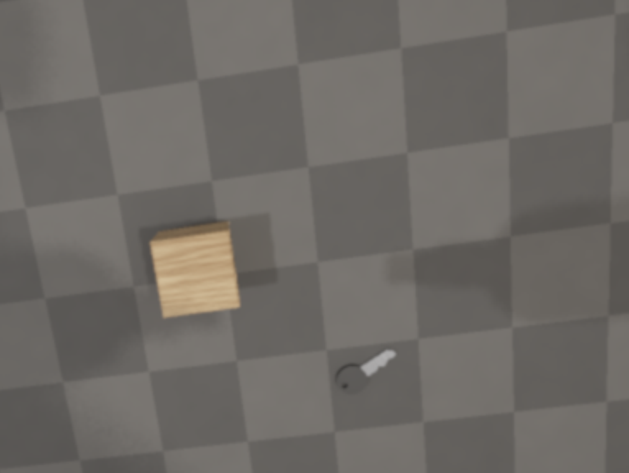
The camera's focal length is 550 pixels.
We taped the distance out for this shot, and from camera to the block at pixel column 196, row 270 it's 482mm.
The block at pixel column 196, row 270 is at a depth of 482mm.
